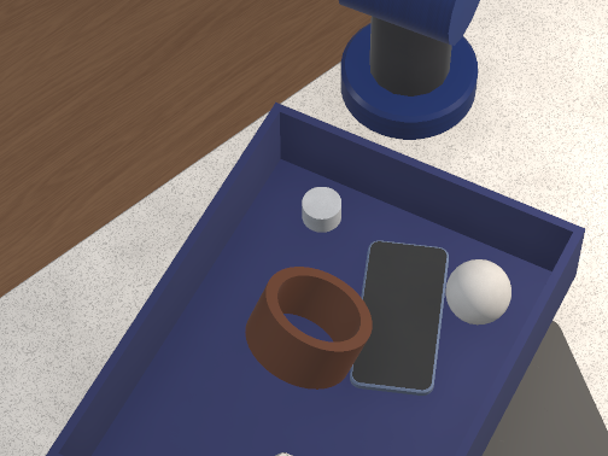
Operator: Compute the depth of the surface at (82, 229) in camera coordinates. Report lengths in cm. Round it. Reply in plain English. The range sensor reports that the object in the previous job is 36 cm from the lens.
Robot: The camera depth at the surface at (82, 229) is 297 cm.
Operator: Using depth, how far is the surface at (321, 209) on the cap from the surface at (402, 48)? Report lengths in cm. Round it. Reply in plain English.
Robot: Between the surface at (321, 209) on the cap and the surface at (402, 48), the distance is 16 cm.
